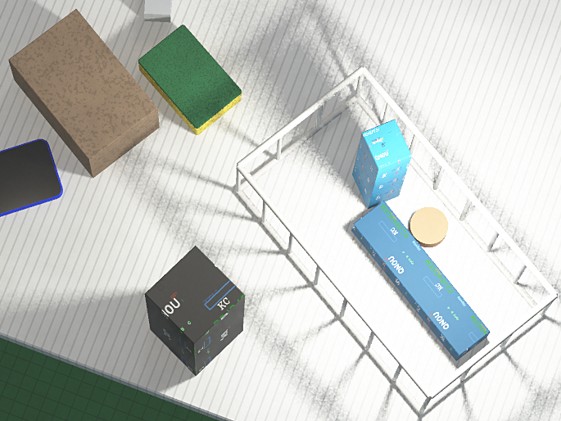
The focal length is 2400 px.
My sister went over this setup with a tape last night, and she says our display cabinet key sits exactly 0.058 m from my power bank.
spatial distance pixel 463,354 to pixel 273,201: 0.3 m
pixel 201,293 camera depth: 2.5 m
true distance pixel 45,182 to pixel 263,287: 0.3 m
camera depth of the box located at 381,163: 2.5 m
